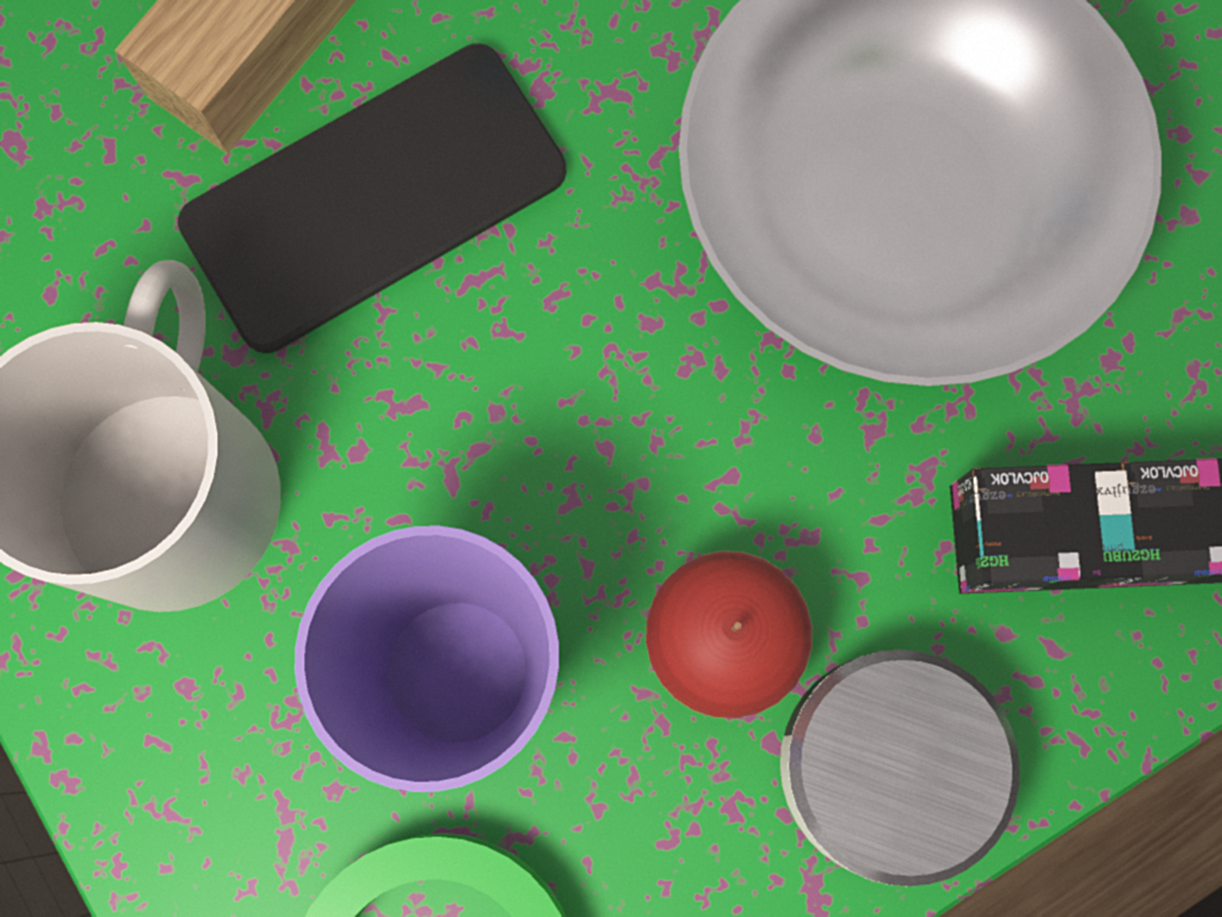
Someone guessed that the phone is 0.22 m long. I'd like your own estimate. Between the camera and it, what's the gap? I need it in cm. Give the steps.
Physical size: about 15.1 cm
Edges: (213, 287), (530, 104)
Size in the image = sqrt((530 - 213)^2 + (287 - 104)^2) = 366 px
Focal length: about 1460 px
Depth = focal length * physical size / size in the image = 1460 * 15.1 / 366 = 60.2 cm
